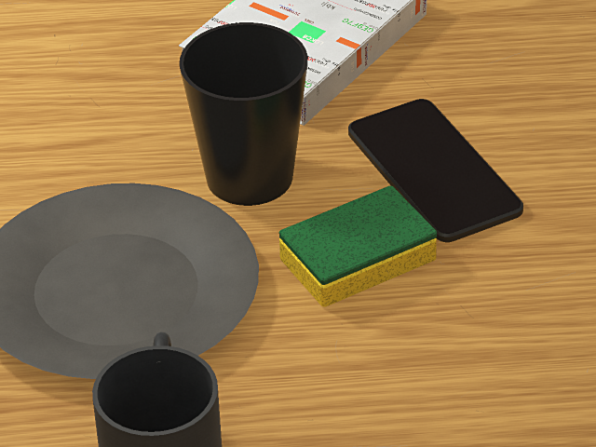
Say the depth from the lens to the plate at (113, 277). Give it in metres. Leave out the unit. 1.57
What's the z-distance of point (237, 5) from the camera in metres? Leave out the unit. 1.77
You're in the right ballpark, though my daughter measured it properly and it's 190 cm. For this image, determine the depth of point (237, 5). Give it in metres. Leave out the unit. 1.9
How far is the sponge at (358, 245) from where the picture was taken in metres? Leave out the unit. 1.67
